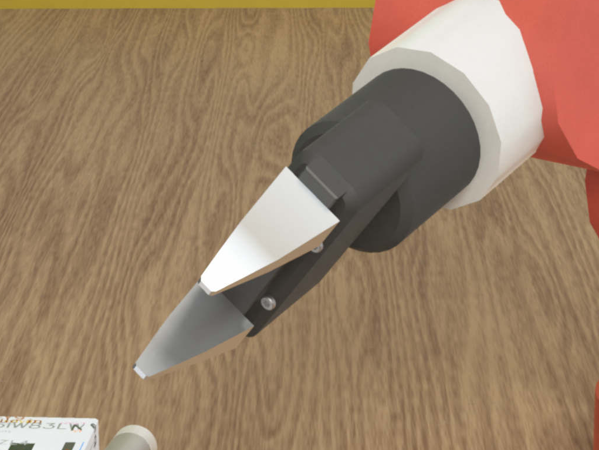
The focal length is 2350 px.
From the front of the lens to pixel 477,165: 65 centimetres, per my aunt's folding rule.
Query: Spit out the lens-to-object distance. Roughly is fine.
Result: 65 centimetres
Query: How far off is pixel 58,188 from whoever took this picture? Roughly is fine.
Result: 114 centimetres
